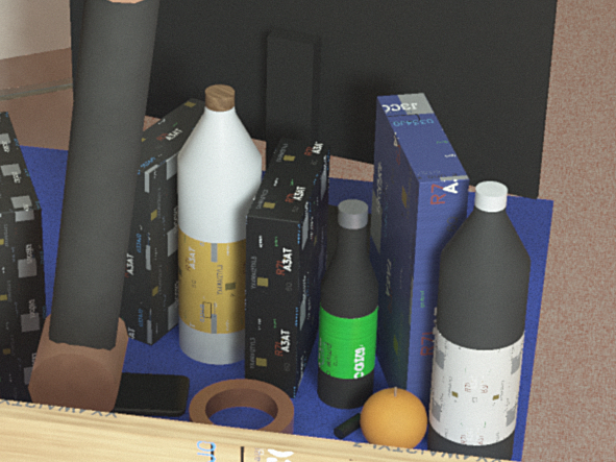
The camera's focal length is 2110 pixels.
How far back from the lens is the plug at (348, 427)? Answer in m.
2.19 meters.
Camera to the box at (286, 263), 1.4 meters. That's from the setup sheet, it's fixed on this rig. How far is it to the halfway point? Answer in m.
0.7 meters.
